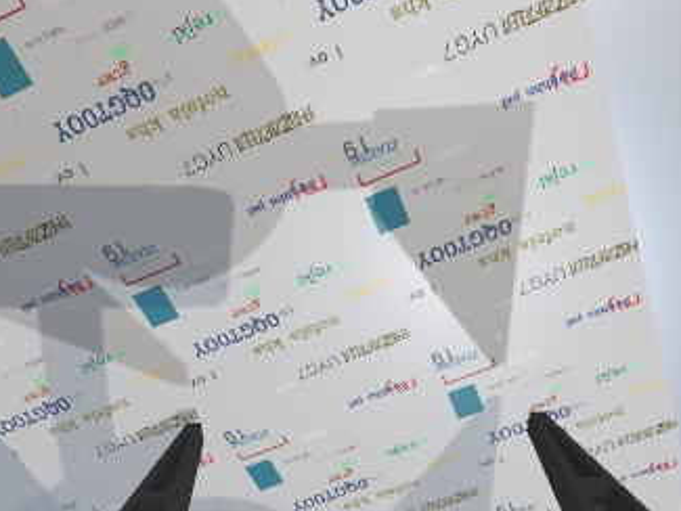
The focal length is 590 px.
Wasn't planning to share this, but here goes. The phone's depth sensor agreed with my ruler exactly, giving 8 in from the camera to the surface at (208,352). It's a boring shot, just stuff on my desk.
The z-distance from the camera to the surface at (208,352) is 8 in.
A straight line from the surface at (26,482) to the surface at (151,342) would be 3 in long.
